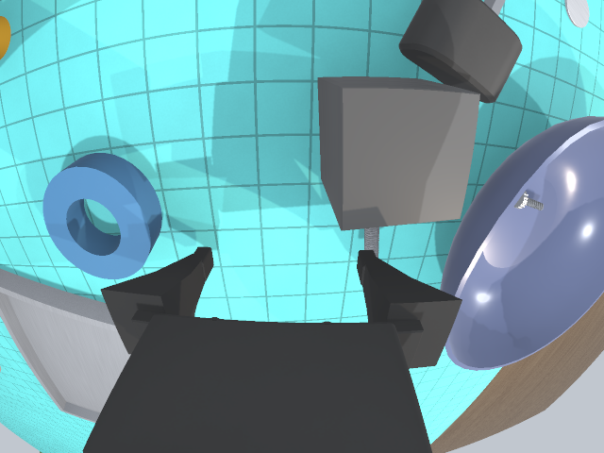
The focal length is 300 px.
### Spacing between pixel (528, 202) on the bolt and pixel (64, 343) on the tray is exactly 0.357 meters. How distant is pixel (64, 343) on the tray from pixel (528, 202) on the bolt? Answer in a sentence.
I'll go with the given 0.357 meters.

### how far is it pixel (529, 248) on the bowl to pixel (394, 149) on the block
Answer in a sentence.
It comes to 0.169 meters.

